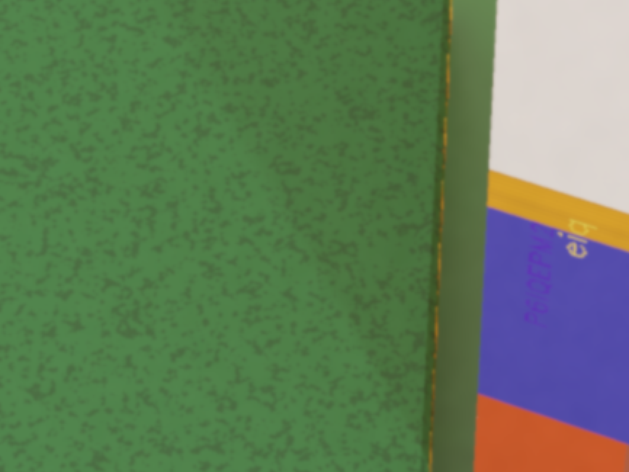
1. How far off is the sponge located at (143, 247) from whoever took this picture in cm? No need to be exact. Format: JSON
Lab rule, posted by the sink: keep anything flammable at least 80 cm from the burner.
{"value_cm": 41}
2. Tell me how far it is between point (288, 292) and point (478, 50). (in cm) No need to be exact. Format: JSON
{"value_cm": 8}
